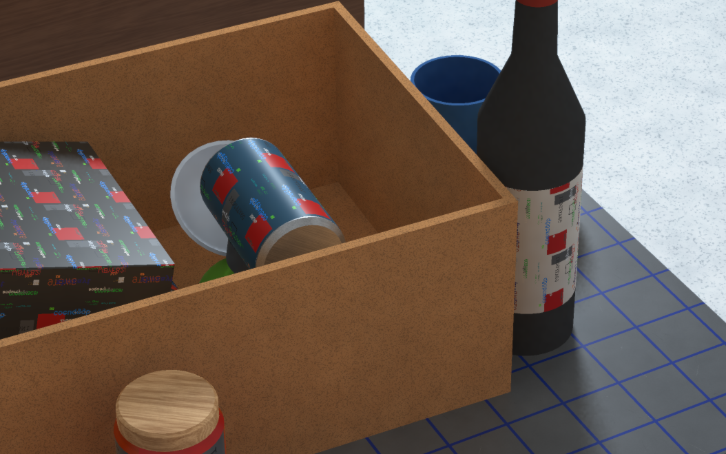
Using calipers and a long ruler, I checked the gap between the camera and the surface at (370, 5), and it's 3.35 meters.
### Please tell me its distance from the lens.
3.35 meters

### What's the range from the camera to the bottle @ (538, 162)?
1.38 meters

